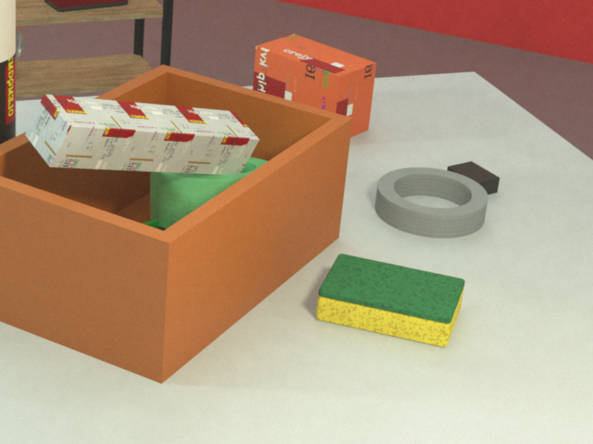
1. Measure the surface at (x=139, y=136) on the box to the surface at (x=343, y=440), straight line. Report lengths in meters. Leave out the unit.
0.291
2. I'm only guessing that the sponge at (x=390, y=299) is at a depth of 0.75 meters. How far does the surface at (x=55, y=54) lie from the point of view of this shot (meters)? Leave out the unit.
4.08
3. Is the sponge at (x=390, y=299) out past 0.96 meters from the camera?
yes
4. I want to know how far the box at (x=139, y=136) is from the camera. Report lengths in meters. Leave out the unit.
1.109
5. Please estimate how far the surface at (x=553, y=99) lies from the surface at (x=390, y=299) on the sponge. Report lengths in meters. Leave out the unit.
3.073
